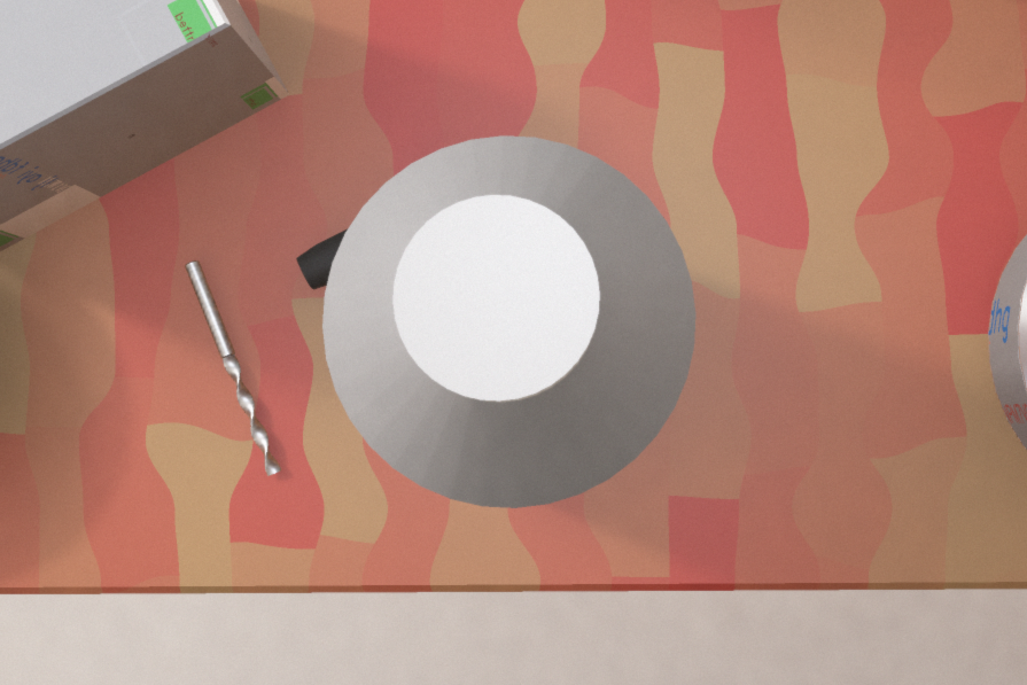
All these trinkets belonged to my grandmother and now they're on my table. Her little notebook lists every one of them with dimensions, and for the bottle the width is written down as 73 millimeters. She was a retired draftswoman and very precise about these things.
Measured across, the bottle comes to 73 millimeters.
